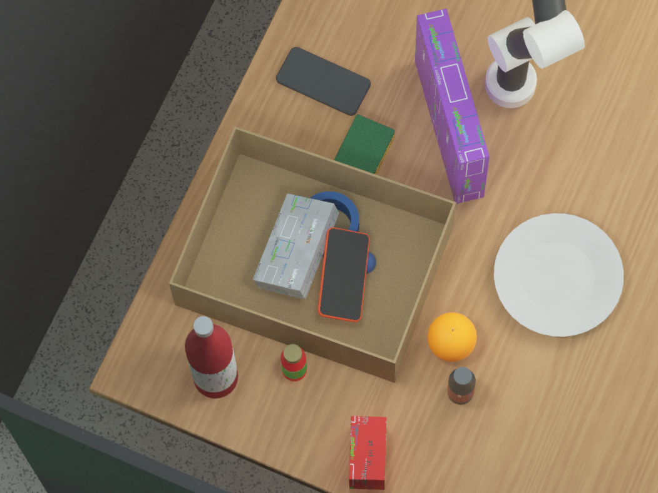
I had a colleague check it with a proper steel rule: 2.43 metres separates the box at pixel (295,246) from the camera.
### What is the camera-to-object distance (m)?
2.43 metres

